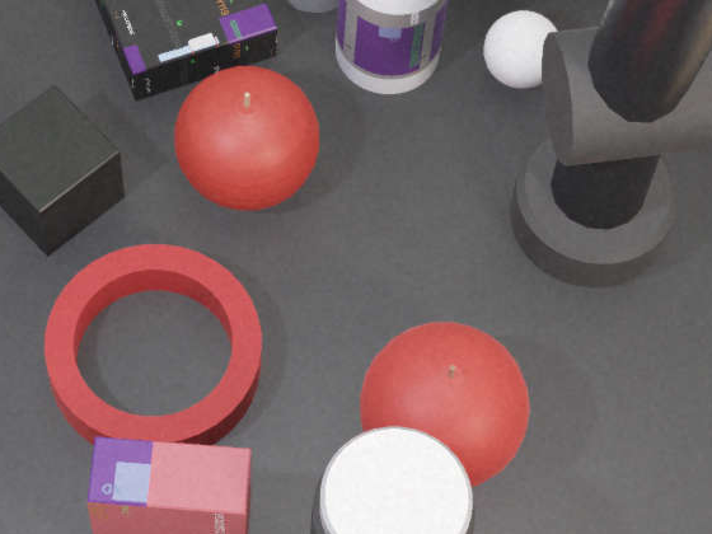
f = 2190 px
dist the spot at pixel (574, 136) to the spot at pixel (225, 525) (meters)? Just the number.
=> 0.229
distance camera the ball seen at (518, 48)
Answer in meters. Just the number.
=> 1.104
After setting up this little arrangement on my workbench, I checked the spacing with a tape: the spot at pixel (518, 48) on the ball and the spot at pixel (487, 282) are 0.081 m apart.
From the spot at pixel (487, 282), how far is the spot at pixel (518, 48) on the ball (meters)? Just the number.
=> 0.081
